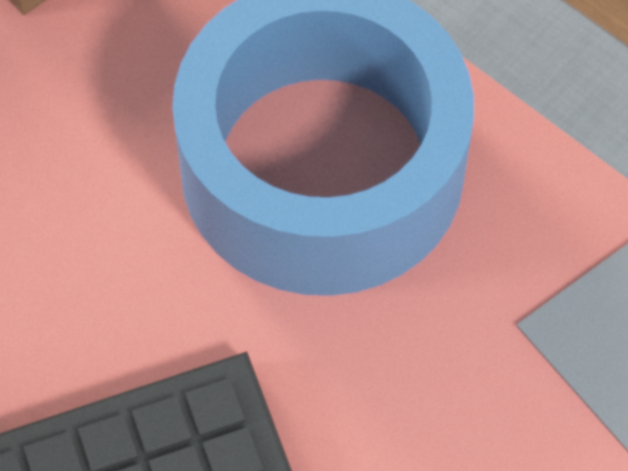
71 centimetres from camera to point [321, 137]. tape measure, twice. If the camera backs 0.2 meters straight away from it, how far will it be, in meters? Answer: 0.91 meters
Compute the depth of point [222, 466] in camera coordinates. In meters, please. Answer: 0.633 meters
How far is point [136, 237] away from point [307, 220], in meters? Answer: 0.081 meters
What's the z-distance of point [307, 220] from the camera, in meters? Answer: 0.64 meters
